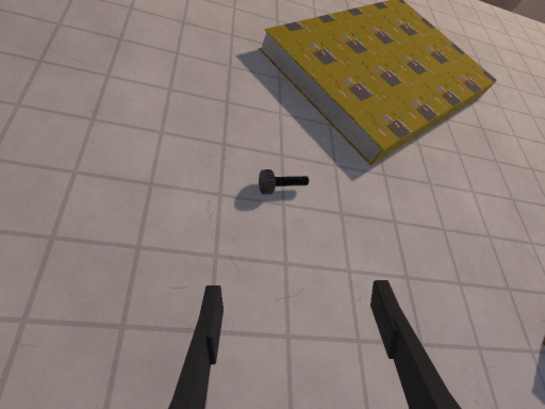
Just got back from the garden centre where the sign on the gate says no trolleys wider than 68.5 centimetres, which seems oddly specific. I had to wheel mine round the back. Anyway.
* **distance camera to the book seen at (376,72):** 38.9 centimetres
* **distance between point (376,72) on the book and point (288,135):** 13.2 centimetres
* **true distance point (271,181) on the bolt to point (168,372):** 14.4 centimetres
